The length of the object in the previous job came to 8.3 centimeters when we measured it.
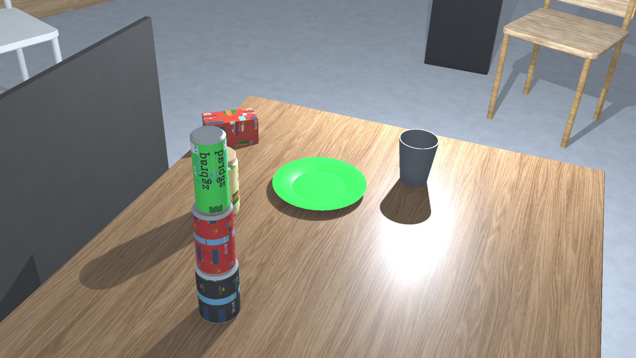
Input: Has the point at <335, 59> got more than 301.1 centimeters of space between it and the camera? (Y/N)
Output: Y
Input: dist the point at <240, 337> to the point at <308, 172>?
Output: 52.7 centimeters
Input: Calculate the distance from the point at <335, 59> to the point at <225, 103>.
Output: 80.4 centimeters
